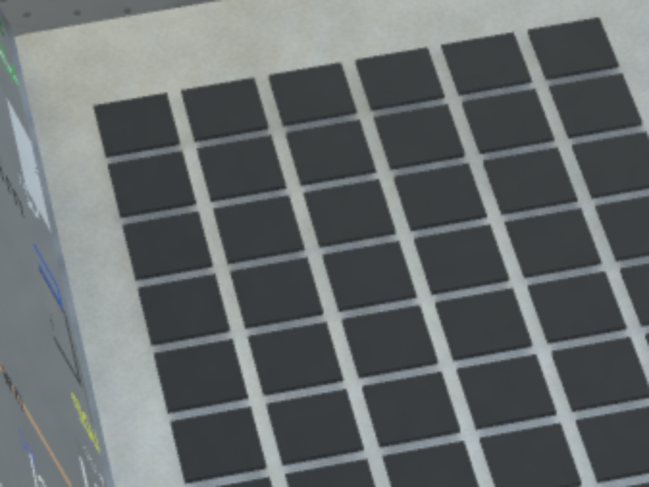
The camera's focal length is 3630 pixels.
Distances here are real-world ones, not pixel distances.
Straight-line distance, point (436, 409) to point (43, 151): 11.3 cm.
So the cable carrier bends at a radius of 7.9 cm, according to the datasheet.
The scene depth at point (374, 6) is 79.1 cm.
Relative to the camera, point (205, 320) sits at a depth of 72.2 cm.
